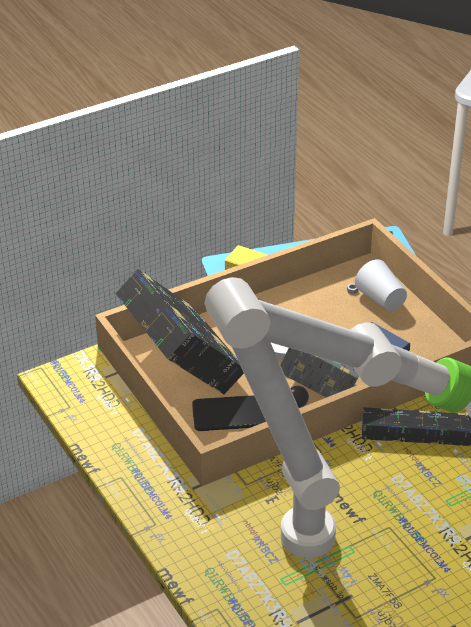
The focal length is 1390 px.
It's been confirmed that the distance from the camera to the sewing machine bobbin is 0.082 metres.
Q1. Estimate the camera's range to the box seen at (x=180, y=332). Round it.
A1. Maybe 2.3 metres.

